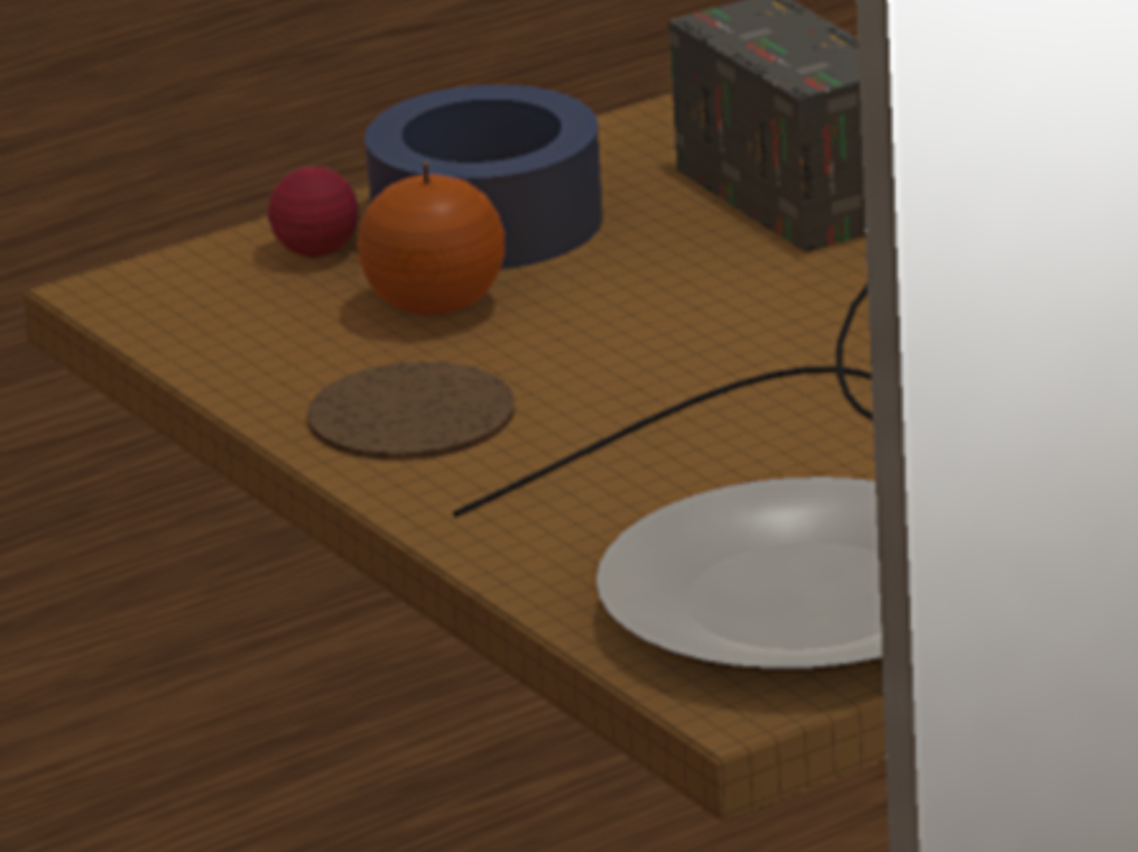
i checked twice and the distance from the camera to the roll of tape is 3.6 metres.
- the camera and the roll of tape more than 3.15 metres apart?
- Yes
